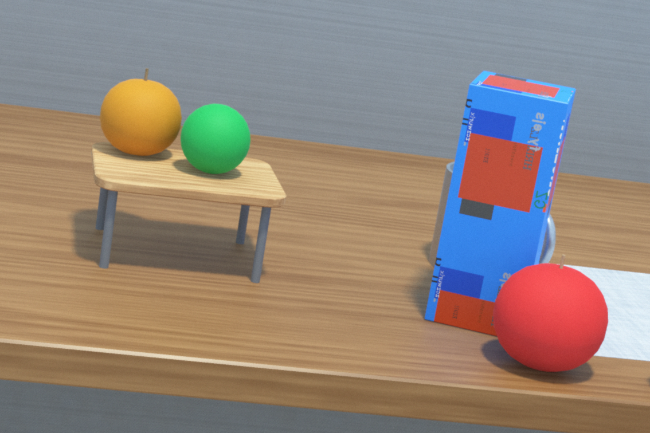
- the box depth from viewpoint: 110.8 cm
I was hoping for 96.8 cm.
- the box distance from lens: 110.8 cm
